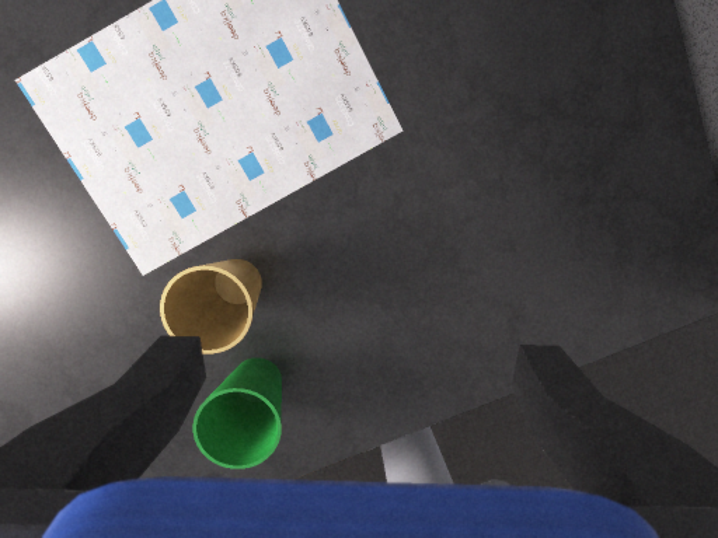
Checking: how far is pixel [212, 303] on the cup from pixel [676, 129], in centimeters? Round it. 50 cm
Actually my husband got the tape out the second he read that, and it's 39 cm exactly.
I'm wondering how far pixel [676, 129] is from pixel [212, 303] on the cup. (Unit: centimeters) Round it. 39 cm
